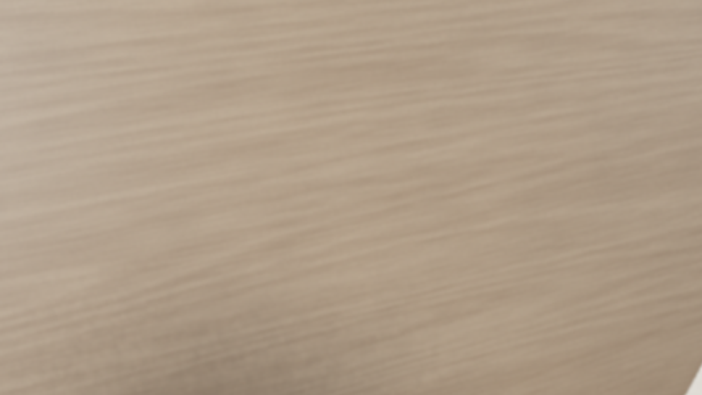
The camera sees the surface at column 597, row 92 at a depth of 25.9 cm.
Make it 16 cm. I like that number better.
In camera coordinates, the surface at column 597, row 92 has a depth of 25.9 cm.
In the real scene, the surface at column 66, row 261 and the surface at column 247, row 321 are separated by 4.5 cm, point to point.
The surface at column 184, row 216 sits 20.9 cm from the camera.
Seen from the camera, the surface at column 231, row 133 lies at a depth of 21.4 cm.
